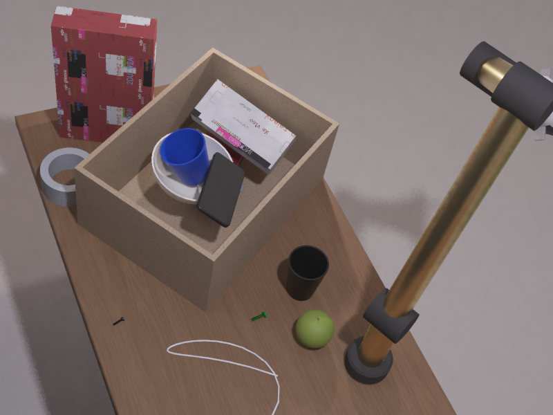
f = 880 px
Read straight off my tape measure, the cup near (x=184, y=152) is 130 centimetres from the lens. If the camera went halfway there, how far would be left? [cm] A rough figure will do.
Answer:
65 centimetres
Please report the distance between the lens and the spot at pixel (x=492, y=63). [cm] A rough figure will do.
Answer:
~100 centimetres
